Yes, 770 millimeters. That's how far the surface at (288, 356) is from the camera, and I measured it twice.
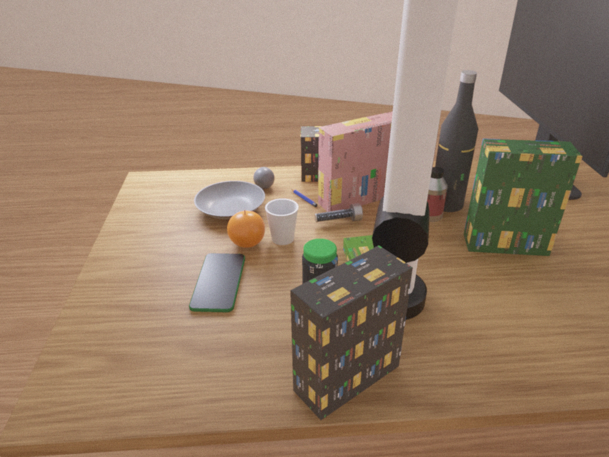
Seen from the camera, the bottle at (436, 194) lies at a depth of 1044 millimeters.
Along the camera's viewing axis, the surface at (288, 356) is 770 millimeters out.
